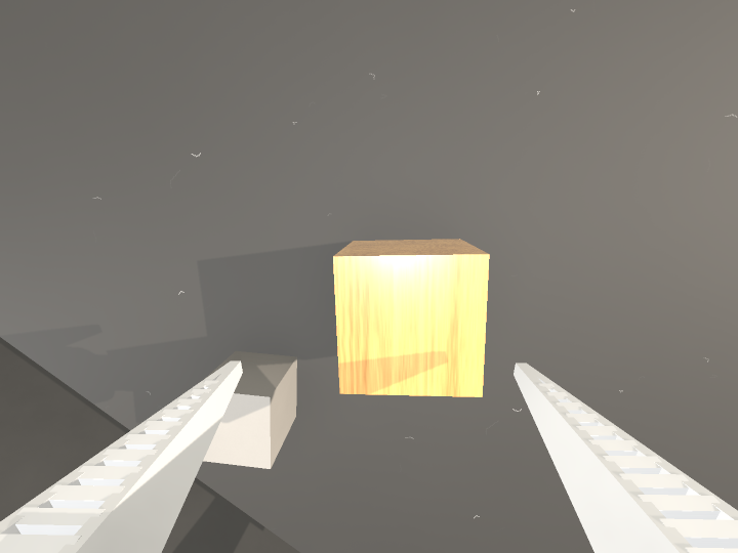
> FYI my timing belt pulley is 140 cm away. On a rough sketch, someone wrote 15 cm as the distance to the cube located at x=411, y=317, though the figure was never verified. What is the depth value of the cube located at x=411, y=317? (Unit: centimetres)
13.2 cm
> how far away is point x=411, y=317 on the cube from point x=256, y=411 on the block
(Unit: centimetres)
9.4 cm
